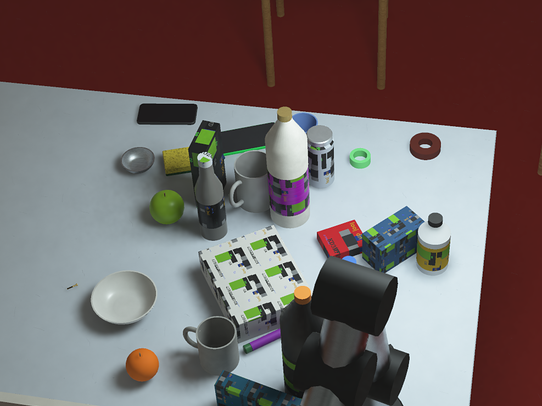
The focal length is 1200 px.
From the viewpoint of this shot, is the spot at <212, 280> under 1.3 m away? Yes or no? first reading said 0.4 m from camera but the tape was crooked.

no

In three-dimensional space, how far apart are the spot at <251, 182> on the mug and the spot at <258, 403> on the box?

0.5 m

